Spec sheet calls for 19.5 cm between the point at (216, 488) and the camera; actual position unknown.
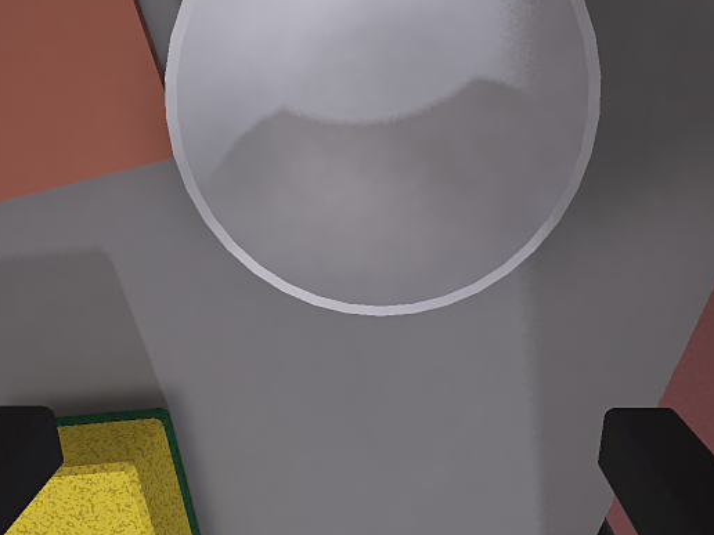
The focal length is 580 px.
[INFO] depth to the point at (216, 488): 22.7 cm
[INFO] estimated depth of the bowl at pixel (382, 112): 17.6 cm
